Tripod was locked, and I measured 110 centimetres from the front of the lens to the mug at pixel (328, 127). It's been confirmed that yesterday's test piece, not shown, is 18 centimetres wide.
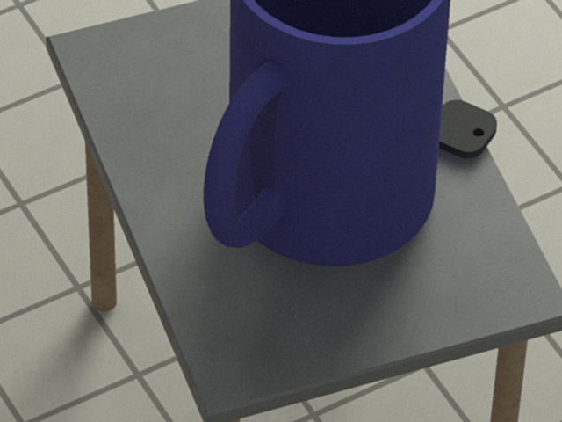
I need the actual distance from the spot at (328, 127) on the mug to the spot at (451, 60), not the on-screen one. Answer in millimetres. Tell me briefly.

It comes to 320 millimetres.

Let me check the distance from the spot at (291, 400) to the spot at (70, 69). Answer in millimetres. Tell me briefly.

168 millimetres

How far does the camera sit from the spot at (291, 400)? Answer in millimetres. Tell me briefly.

The camera is 1123 millimetres from the spot at (291, 400).

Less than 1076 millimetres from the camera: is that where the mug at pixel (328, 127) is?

No

